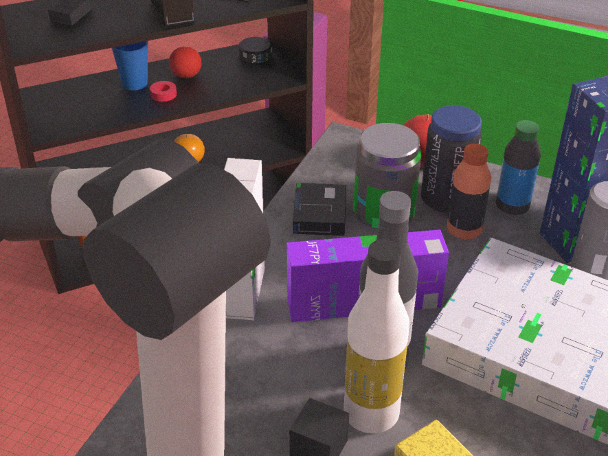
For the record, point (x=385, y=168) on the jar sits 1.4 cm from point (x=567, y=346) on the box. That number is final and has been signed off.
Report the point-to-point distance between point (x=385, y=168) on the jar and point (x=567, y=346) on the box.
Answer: It looks closer to 32 cm, so I'd double-check that 1.4 cm.
